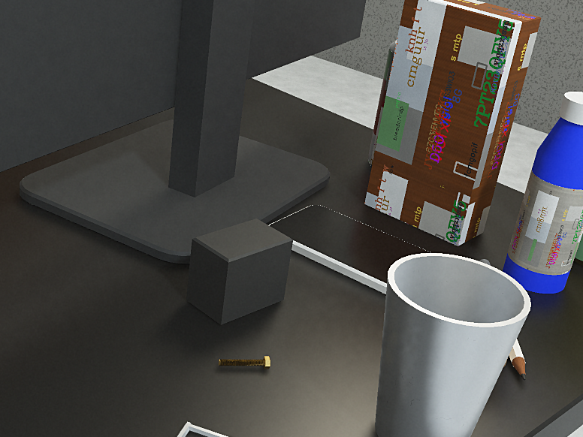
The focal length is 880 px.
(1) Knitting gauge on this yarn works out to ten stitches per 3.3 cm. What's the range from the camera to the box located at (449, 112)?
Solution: 64.7 cm.
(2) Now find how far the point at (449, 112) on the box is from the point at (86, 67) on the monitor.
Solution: 26.1 cm.
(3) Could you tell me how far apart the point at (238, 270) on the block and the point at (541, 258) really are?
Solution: 22.1 cm.
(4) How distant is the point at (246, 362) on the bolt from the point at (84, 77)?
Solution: 20.6 cm.
